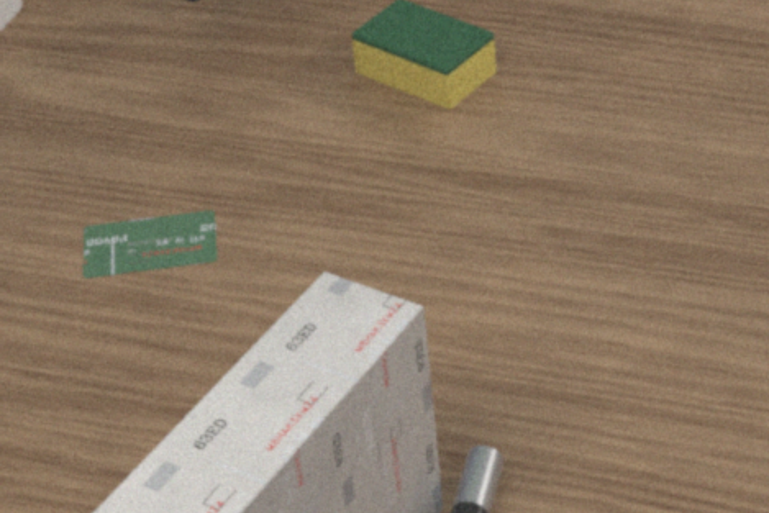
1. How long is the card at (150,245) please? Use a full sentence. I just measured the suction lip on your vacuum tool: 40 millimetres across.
The overall length of the card at (150,245) works out to 86 millimetres.
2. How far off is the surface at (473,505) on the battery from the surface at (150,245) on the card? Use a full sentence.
Measured in 3D, the distance from the surface at (150,245) on the card to the surface at (473,505) on the battery is 335 millimetres.
